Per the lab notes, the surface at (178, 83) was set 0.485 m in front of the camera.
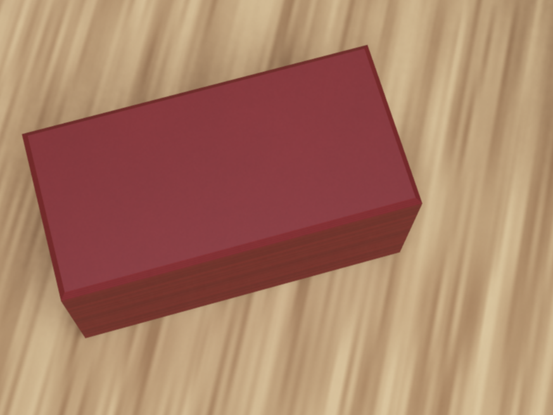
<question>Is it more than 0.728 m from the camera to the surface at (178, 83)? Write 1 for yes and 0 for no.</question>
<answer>0</answer>
